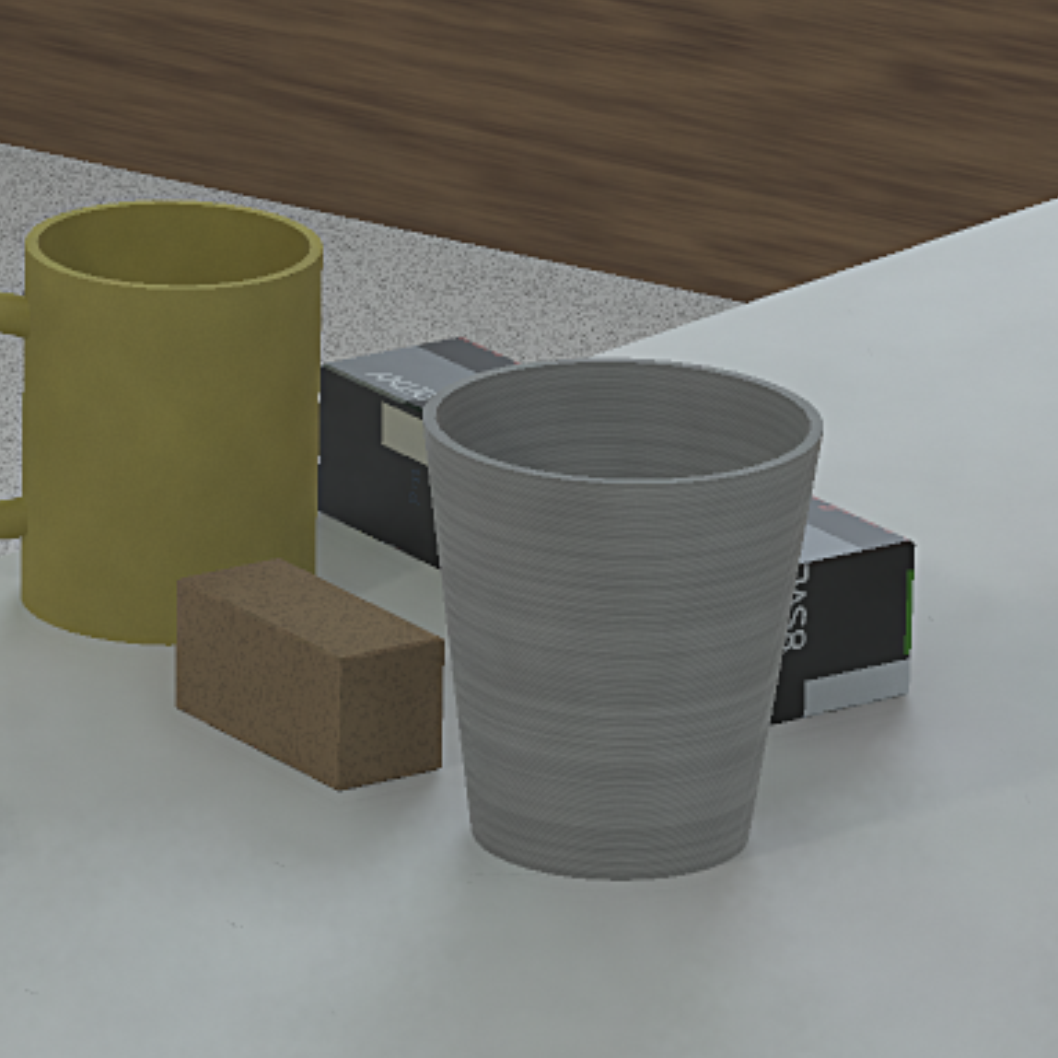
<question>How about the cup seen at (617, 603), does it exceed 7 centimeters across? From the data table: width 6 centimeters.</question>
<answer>no</answer>
